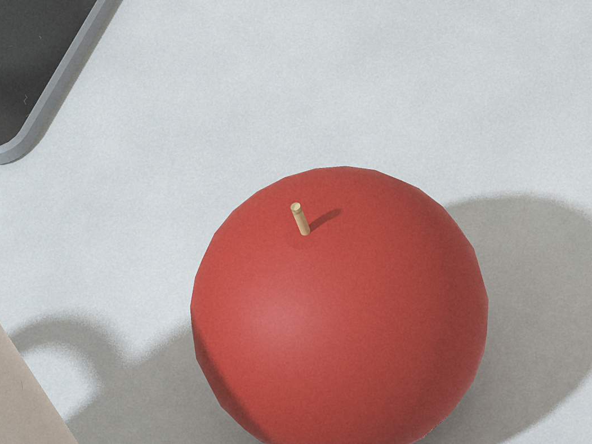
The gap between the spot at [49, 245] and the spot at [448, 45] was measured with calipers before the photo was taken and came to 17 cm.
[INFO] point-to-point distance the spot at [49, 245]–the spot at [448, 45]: 17 cm
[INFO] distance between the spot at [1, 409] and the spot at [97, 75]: 27 cm
